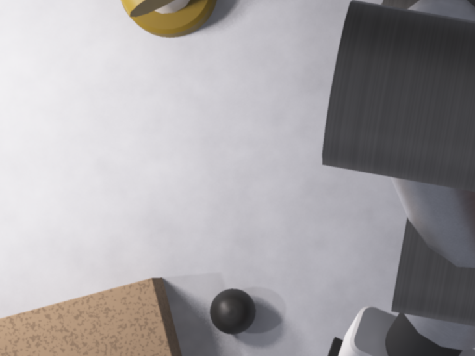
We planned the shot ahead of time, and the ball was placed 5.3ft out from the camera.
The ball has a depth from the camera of 5.3ft.
